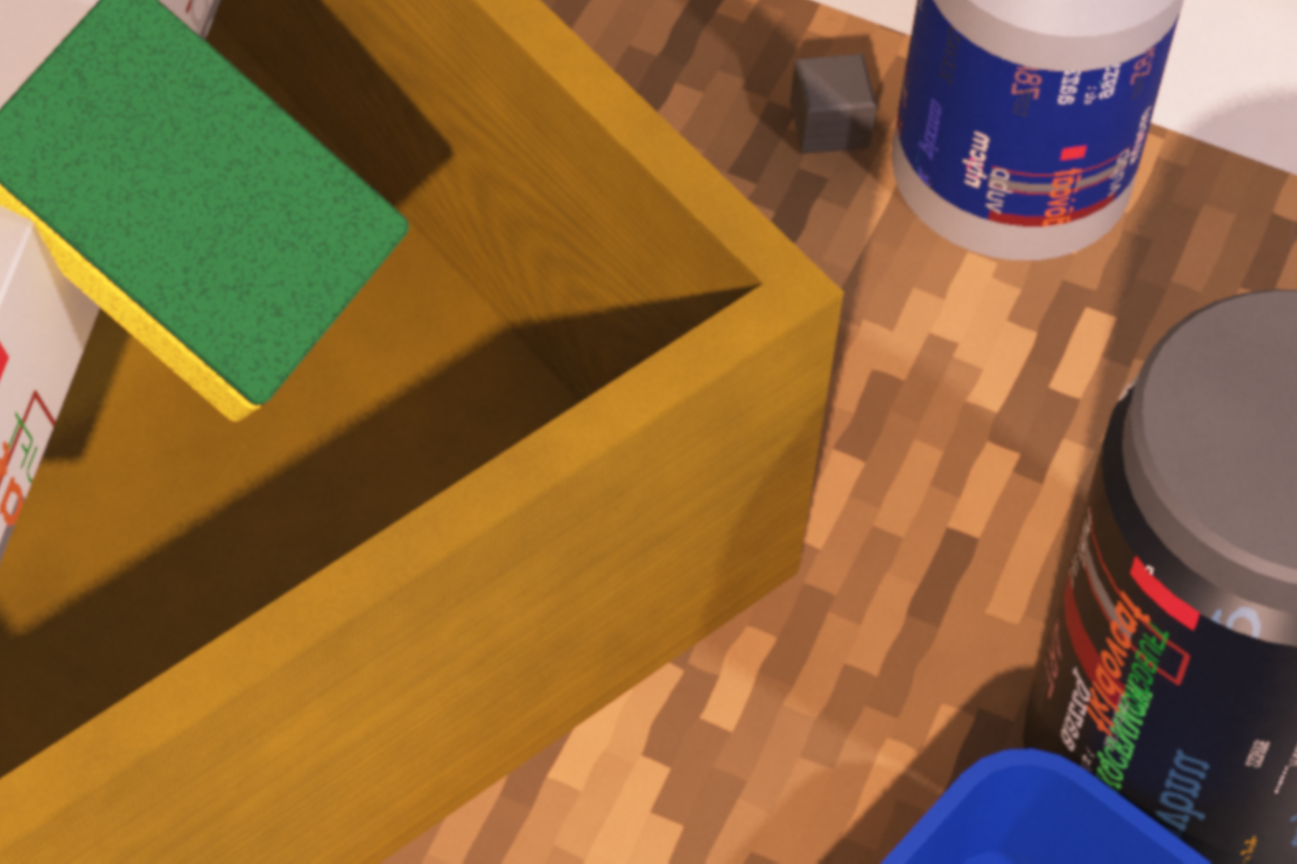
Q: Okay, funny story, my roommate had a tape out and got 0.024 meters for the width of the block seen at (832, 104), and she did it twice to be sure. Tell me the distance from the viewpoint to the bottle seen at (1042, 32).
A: about 0.894 meters
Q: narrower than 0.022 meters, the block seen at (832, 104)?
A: no
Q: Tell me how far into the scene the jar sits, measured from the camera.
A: about 0.726 meters
